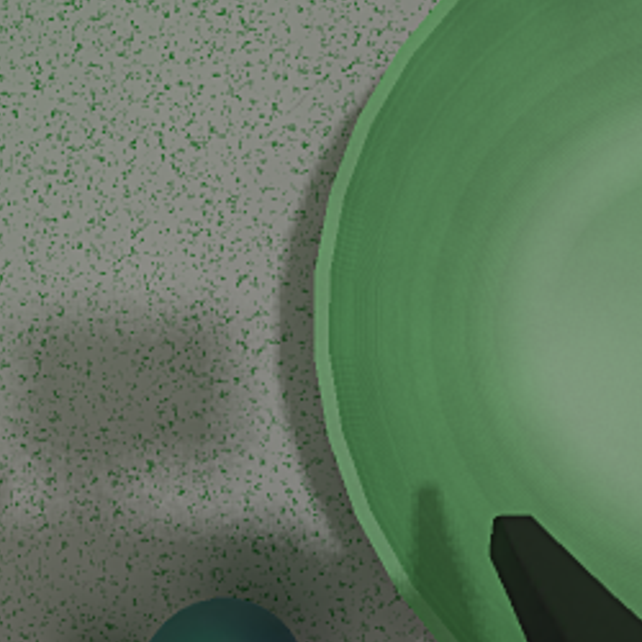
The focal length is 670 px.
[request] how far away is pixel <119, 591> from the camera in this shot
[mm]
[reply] About 167 millimetres
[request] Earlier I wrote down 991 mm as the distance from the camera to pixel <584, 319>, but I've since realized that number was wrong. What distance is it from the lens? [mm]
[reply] About 166 millimetres
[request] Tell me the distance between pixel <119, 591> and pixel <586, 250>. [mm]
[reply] About 145 millimetres
